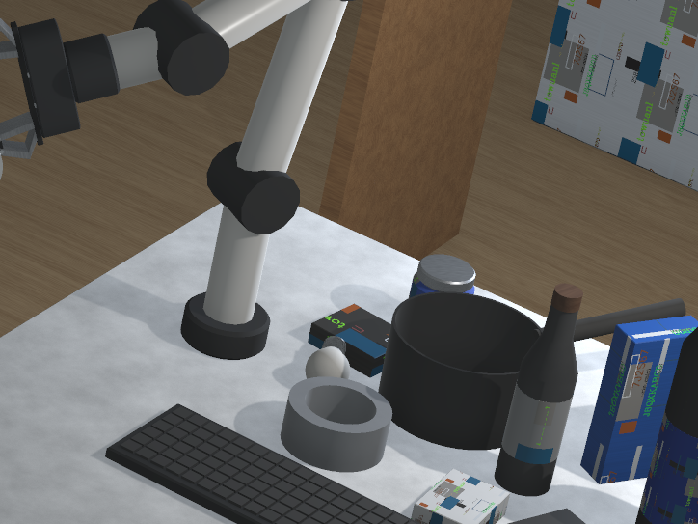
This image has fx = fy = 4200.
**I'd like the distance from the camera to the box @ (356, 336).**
roughly 453 cm

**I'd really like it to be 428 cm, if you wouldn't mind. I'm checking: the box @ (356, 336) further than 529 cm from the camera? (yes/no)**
no

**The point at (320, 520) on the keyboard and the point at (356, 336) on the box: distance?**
roughly 37 cm

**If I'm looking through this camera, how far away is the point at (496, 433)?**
roughly 442 cm

